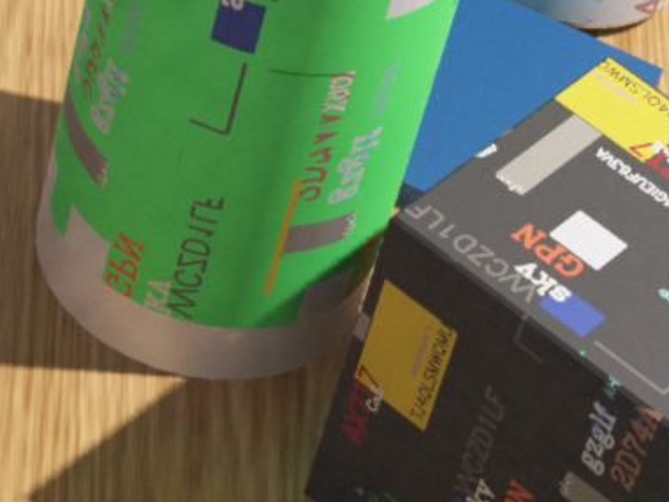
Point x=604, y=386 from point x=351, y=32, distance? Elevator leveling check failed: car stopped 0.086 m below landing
0.078 m.
